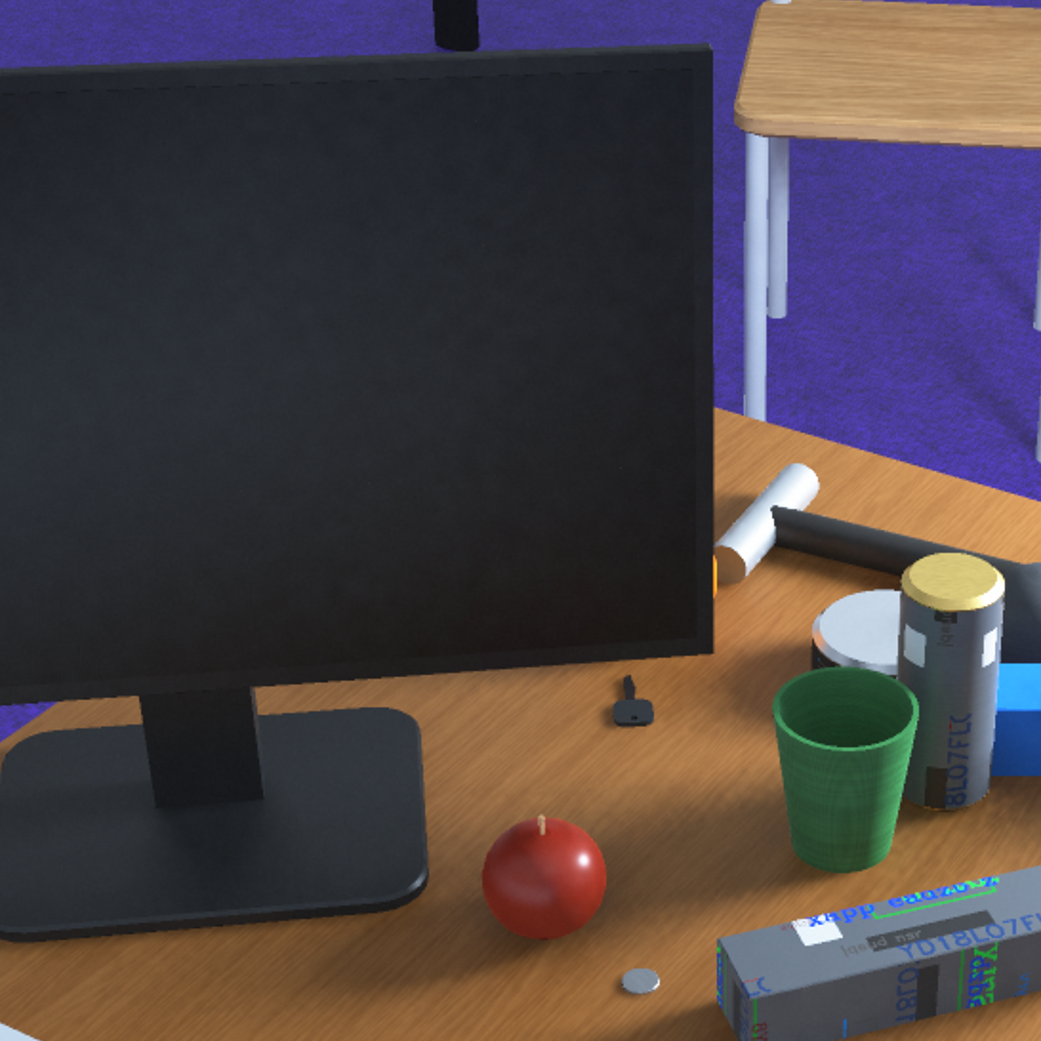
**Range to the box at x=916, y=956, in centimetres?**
approximately 120 cm

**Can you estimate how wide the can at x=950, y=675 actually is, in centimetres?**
approximately 5 cm

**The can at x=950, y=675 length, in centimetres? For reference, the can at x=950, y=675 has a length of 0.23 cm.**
About 14 cm, going by the photo. Is 0.23 cm a typo?

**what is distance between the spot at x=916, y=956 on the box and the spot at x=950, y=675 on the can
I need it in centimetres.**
approximately 16.9 cm

